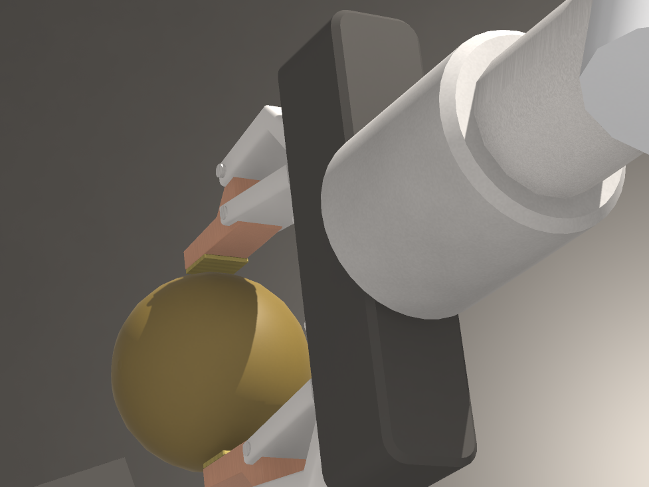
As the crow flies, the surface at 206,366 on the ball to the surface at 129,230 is 131.5 centimetres.
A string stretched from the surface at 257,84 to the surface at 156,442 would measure 139.6 centimetres.
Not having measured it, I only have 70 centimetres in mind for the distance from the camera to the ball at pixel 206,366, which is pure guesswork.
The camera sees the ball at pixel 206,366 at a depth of 64.8 centimetres.
